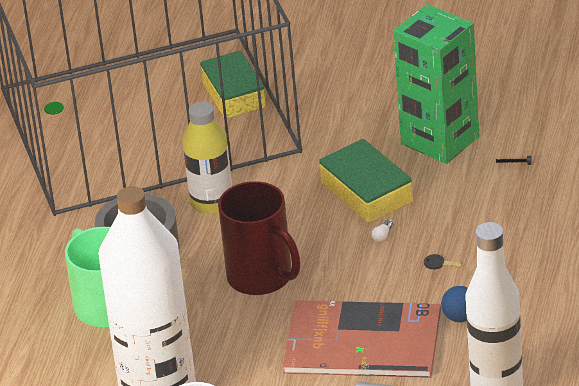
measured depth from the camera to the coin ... 4.01 metres.
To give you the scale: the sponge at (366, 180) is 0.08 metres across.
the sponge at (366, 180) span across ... 0.08 metres.
